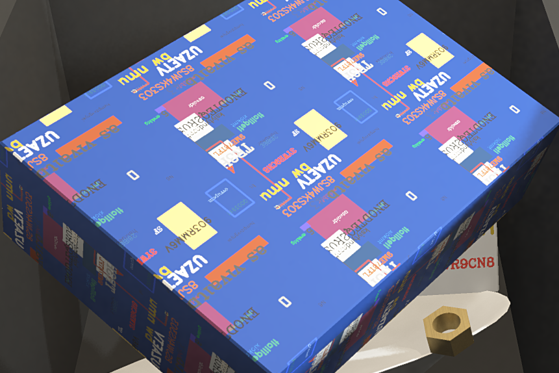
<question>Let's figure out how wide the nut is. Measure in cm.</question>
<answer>approx. 1.9 centimetres</answer>
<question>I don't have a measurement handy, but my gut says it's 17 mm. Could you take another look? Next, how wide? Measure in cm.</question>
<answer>approx. 1.9 centimetres</answer>
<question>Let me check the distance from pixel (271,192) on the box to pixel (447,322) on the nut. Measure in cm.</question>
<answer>approx. 9.9 centimetres</answer>
